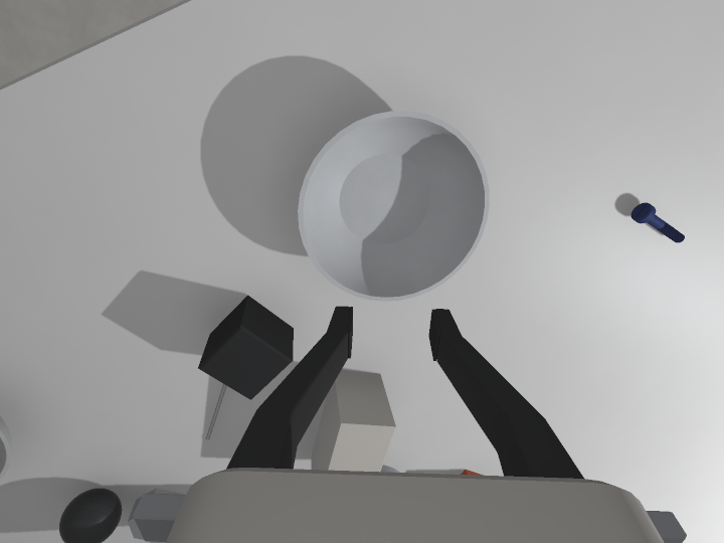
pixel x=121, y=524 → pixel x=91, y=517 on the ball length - 68 millimeters
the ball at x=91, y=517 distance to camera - 312 millimeters
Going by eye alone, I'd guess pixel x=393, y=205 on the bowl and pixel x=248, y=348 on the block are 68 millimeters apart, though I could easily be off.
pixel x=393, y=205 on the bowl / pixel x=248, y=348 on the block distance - 136 millimeters
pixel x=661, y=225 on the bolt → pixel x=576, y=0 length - 175 millimeters
